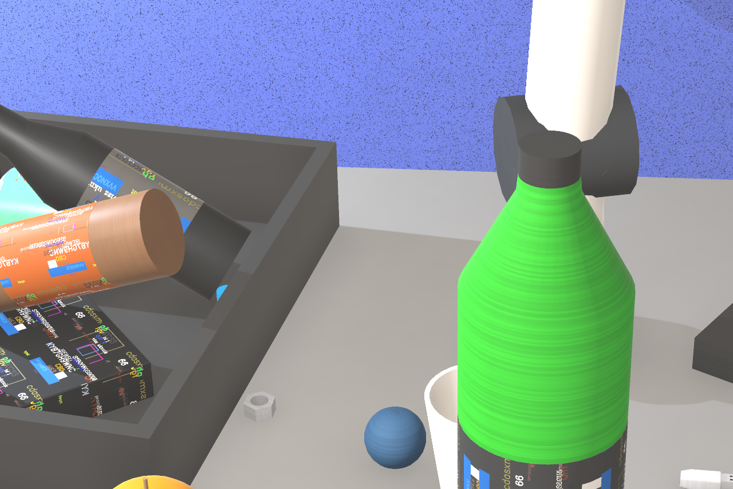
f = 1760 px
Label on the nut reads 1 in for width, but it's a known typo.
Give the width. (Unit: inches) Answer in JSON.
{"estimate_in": 0.8}
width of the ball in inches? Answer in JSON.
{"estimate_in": 1.5}
